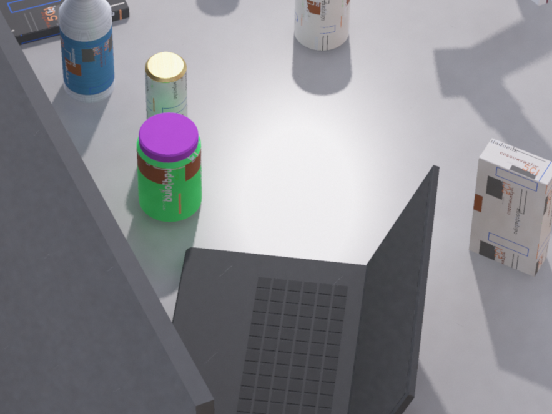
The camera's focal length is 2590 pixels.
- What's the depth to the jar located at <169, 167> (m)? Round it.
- about 3.2m
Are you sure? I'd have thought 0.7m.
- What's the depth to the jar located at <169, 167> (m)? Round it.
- about 3.2m
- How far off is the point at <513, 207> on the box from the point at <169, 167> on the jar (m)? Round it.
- about 0.4m
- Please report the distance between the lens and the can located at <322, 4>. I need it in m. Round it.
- about 3.4m
